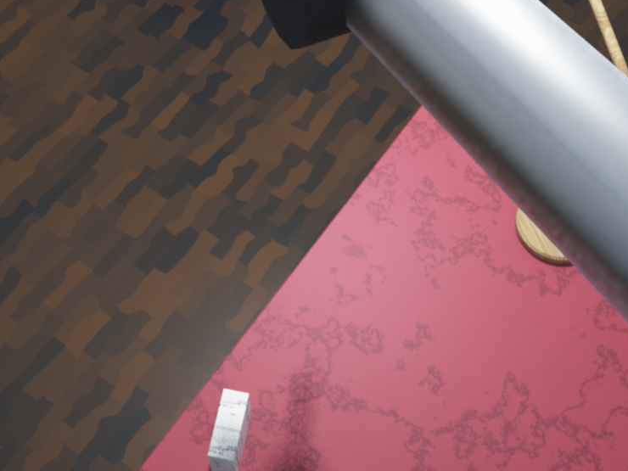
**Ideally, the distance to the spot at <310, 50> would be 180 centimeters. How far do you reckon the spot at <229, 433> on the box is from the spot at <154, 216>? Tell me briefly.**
My estimate is 102 centimeters.

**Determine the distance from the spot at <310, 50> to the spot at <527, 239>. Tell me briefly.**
Straight line: 111 centimeters.

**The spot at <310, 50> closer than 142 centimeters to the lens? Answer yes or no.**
No

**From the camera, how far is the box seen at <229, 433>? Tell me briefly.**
It's 92 centimeters away.

